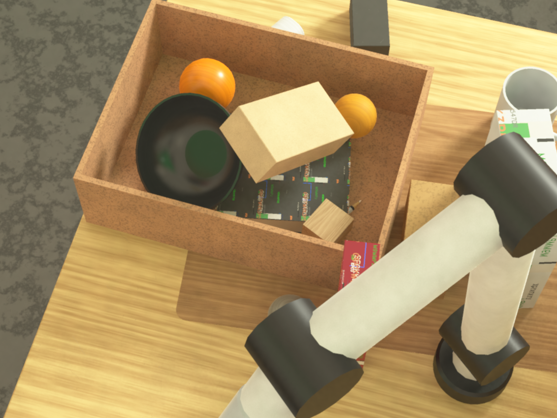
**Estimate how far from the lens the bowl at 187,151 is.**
Its depth is about 152.8 centimeters.

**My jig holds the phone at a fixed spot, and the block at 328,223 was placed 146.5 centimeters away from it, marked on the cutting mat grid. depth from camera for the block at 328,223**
The stated value is 146.5 centimeters.

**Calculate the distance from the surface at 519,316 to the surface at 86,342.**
It comes to 56.1 centimeters.

